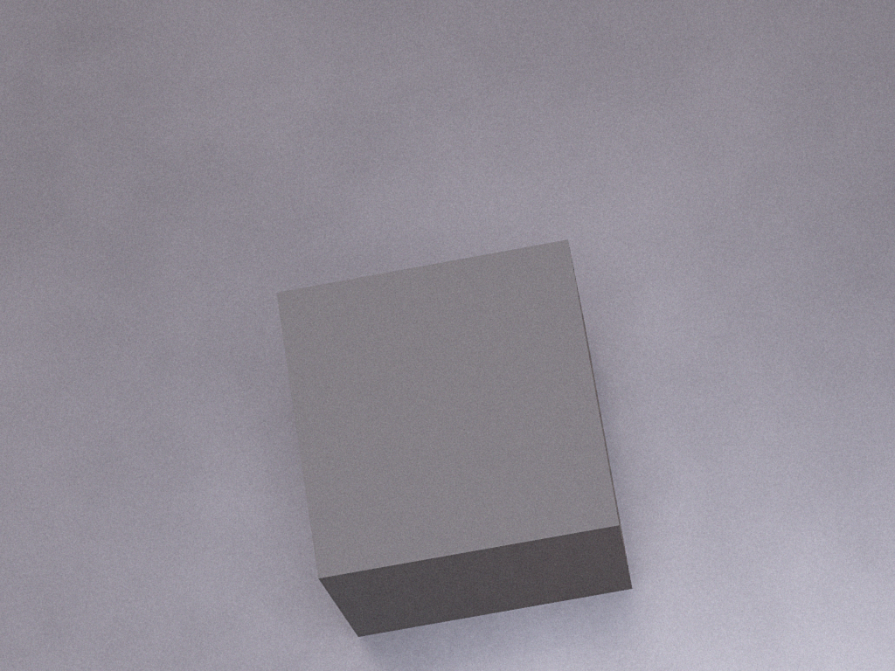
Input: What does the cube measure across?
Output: The physical width of the cube comes out to 6.1 centimetres.
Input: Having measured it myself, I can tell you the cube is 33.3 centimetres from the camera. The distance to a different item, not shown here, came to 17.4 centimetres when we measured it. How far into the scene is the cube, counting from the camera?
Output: The z-distance from the camera to the cube is 33.3 centimetres.
